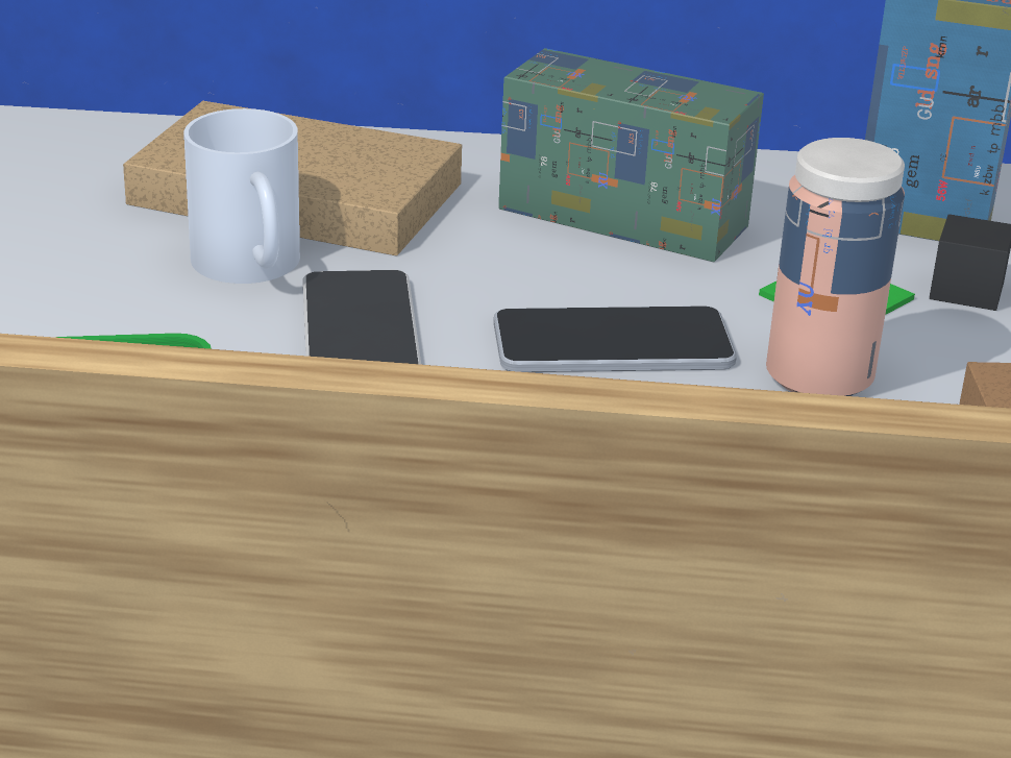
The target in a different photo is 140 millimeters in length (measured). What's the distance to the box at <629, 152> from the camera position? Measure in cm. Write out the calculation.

Actual size ≈ 17.9 cm
Edge pixels: (501, 129), (753, 180)
Size in the image = √((753 − 501)² + (180 − 129)²) = 257 px
Focal length ≈ 1930 px
Depth = focal length × actual size / size in the image = 1930 × 17.9 / 257 = 134.4 cm
